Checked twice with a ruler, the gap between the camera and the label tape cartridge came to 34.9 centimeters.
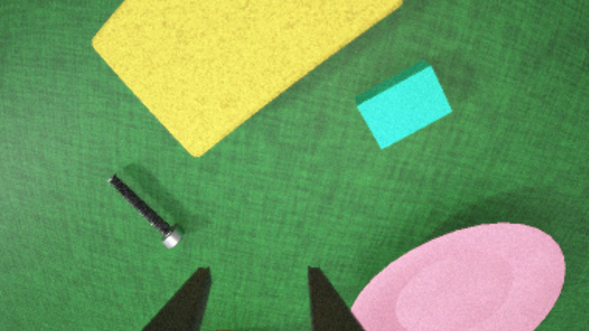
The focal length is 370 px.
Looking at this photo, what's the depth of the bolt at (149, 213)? That's 20.2 centimeters.
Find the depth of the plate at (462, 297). Around 23 centimeters.
